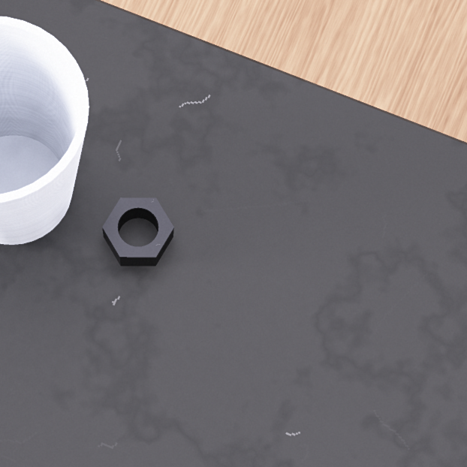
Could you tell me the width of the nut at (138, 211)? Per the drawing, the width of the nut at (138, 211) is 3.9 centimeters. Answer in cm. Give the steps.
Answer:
Physical size ≈ 3.9 cm (as stated)
So the width is 3.9 cm.
